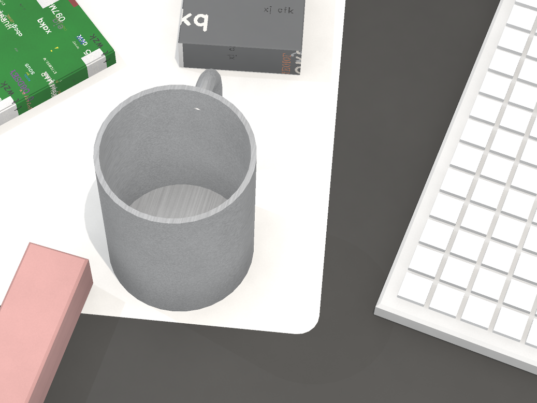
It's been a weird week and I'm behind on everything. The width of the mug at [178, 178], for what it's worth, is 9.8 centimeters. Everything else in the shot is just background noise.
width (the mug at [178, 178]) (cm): 9.8
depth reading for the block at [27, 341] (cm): 88.4
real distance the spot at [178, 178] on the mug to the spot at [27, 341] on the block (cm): 16.8
